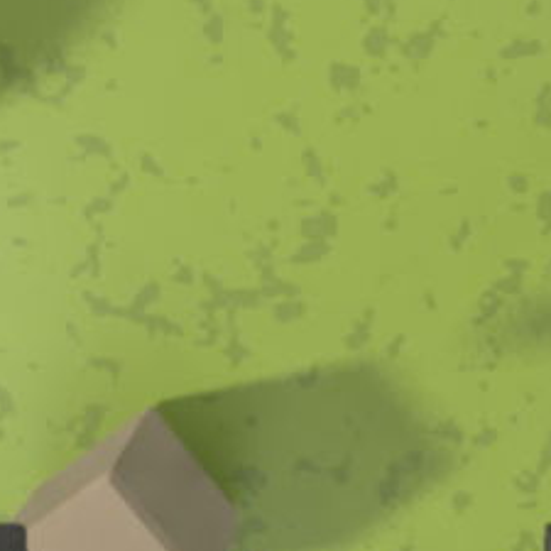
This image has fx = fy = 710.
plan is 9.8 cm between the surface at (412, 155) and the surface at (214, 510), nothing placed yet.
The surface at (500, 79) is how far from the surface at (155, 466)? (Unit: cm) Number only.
11.4
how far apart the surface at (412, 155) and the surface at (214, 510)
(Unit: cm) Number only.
9.2
